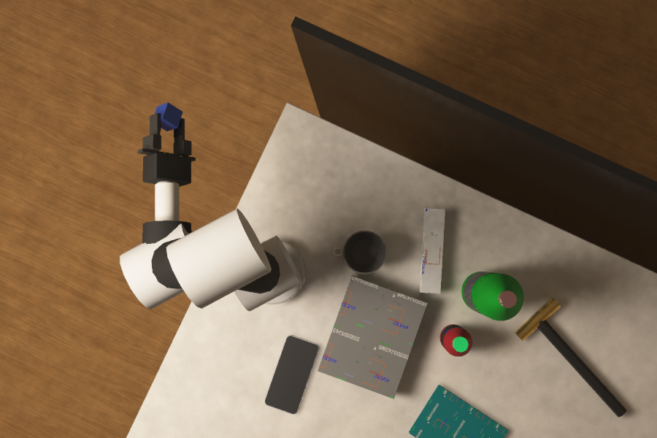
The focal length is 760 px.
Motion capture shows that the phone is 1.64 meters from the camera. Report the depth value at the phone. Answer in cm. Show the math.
Depth ≈ 164.0 cm, as given
No estimate is needed, so the answer is 164.0 cm.
